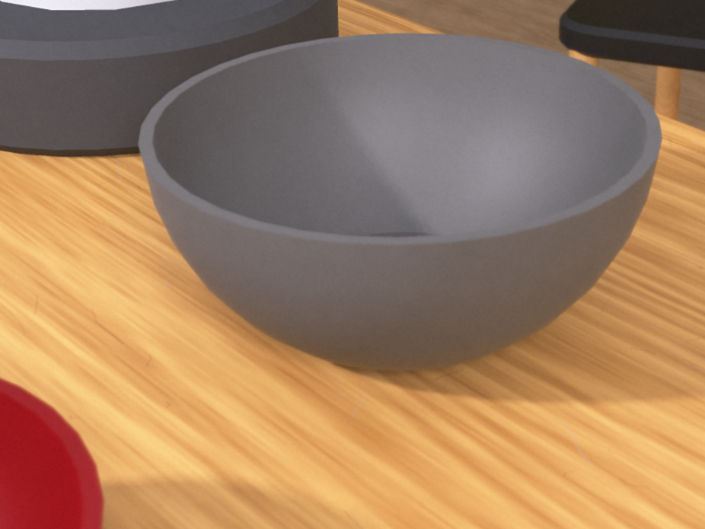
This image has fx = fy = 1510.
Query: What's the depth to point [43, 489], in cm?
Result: About 24.8 cm
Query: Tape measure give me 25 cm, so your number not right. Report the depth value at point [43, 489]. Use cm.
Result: 25 cm
